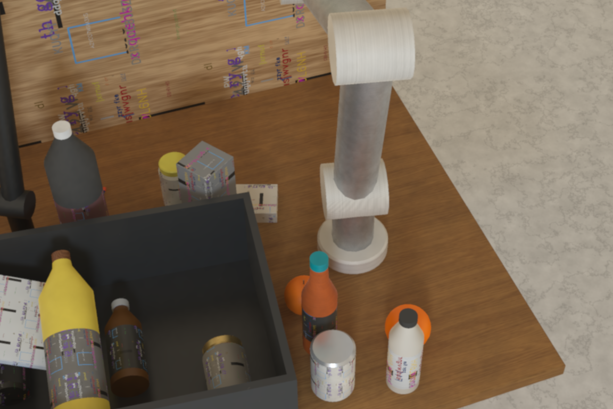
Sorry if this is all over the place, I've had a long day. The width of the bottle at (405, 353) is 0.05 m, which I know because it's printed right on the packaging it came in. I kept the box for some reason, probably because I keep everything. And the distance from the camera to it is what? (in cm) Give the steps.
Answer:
Real size ≈ 5.0 cm (as stated)
Endpoints: (388, 349), (422, 352)
Apparent size = √((422 − 388)² + (352 − 349)²) = 34 px
Focal length ≈ 1030 px
Distance from the camera = focal length × real size ÷ apparent size = 1030 × 5.0 ÷ 34 = 151.5 cm
